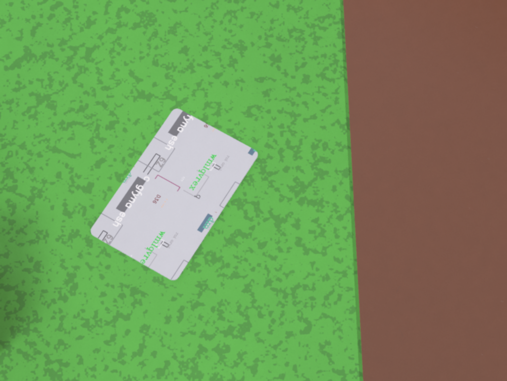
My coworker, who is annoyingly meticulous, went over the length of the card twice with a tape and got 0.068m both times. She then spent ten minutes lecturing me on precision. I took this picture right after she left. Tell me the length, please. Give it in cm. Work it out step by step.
Physical size = 6.8 cm (given)
No estimate is needed, so the answer is 6.8 cm.
